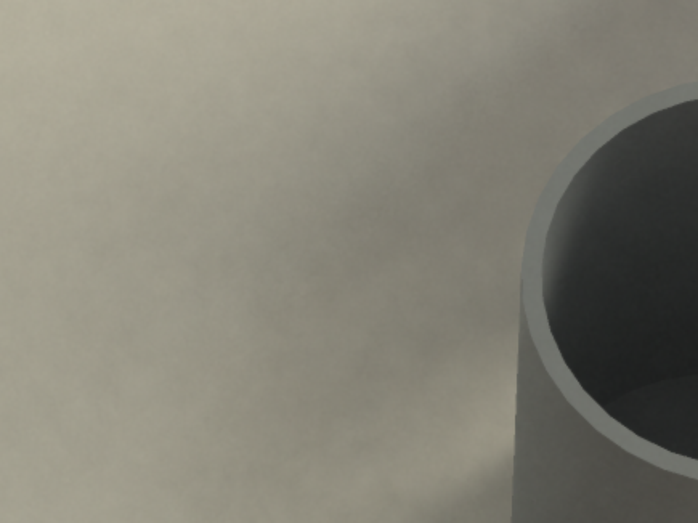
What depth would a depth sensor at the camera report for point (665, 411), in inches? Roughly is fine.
About 37in.

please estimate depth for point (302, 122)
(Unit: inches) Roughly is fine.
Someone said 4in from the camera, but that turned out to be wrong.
About 38in.

